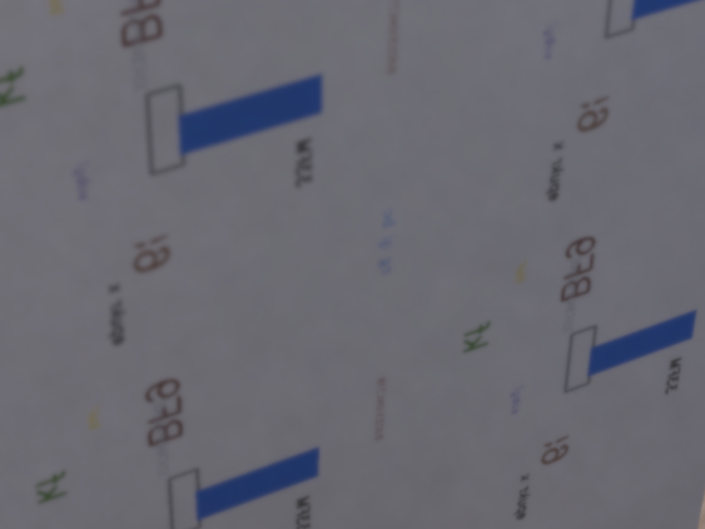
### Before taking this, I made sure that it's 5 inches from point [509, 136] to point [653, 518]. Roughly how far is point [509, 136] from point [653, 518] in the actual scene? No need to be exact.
5 inches

